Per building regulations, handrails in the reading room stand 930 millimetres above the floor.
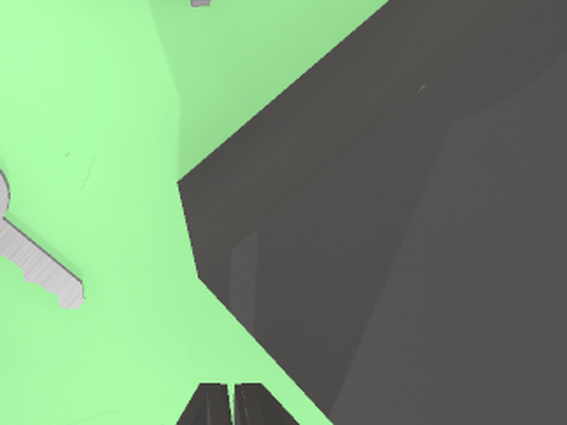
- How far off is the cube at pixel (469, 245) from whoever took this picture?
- 124 millimetres, roughly.
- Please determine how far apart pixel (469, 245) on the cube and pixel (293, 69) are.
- Just about 67 millimetres.
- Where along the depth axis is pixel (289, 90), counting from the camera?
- Estimated at 174 millimetres.
